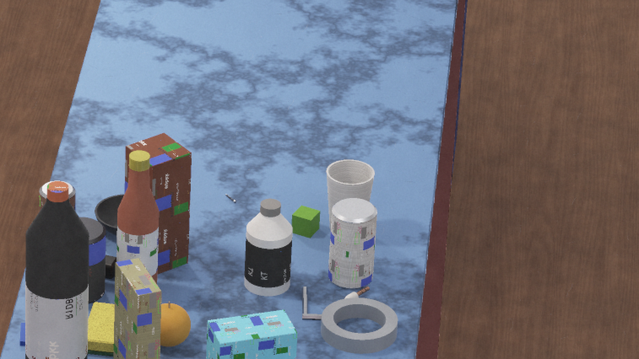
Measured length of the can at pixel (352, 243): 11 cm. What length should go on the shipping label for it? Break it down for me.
Physical span ~ 11.0 cm (your figure)
There's nothing to calculate: the length is 11.0 cm.
